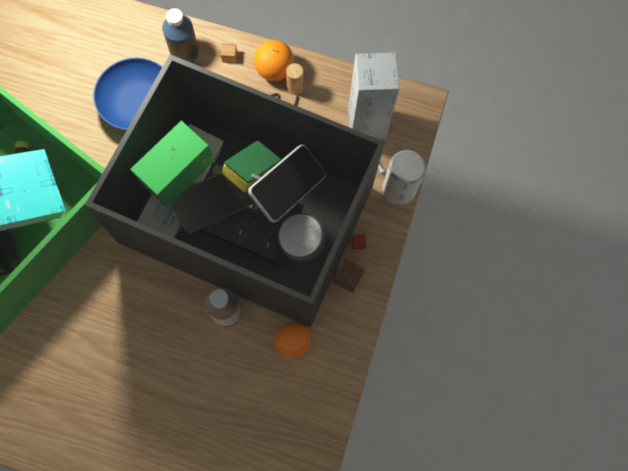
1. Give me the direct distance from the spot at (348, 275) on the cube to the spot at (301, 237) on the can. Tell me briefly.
Around 11.5 cm.
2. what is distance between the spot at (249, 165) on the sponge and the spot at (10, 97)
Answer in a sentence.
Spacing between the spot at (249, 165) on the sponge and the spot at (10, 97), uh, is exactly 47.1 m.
Roughly 47.1 cm. The 47.1 m figure must have the wrong number or unit.
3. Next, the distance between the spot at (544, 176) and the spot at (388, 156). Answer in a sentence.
It comes to 103.4 cm.
